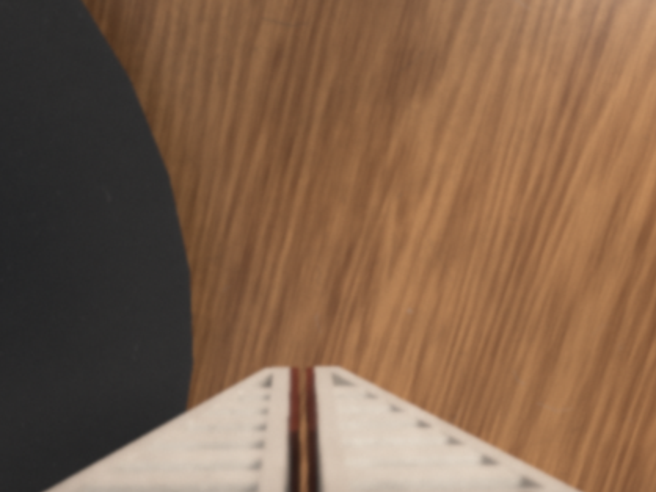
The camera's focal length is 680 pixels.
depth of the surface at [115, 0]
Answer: It's 16.5 centimeters away.
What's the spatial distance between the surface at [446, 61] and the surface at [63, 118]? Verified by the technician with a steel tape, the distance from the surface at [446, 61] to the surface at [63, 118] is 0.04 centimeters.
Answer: It looks closer to 9.4 centimeters, so I'd double-check that 0.04 centimeters.
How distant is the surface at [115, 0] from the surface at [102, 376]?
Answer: That's roughly 9.5 centimeters.
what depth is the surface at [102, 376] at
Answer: That's 17.1 centimeters.
